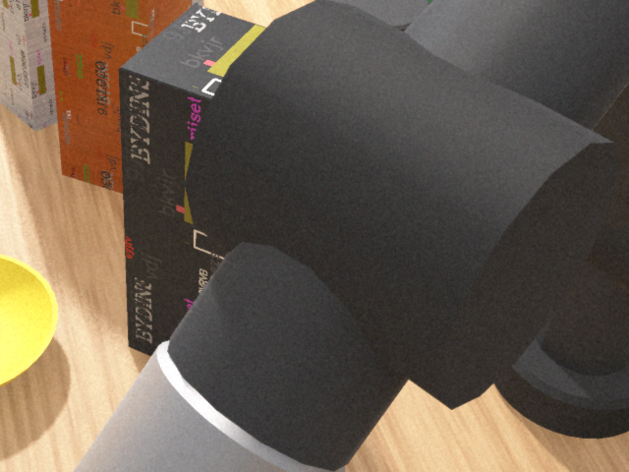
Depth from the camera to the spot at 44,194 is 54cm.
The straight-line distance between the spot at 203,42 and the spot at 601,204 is 21.4cm.
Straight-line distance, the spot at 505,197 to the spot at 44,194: 40.4cm.
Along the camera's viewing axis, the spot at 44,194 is 54cm out.
